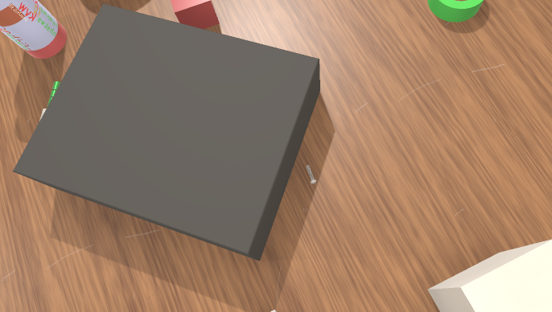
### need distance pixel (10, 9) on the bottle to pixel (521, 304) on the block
17.2 inches

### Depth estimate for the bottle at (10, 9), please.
14.3 inches

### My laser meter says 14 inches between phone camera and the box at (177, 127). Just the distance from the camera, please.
14 inches

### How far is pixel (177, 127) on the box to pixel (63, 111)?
4.1 inches

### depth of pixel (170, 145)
13.8 inches

